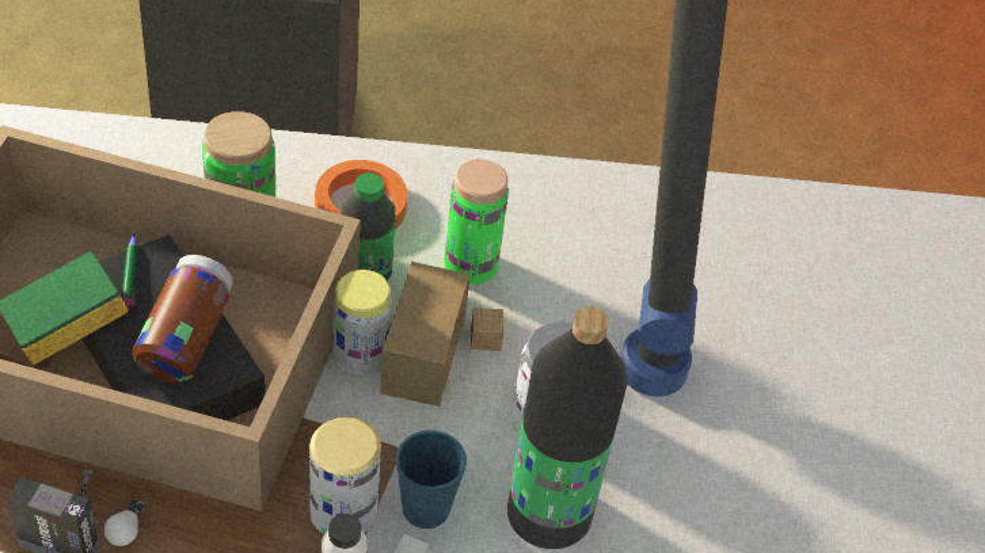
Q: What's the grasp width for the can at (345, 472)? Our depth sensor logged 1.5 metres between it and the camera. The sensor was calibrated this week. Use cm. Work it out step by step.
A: Depth: about 150.0 cm (your figure)
Edges: (311, 475), (379, 475)
Span in the image = 379 - 311 = 68 px
Focal length: about 1570 px
Physical span = depth * span in the image / focal length = 150.0 * 68 / 1570 = 6.5 cm
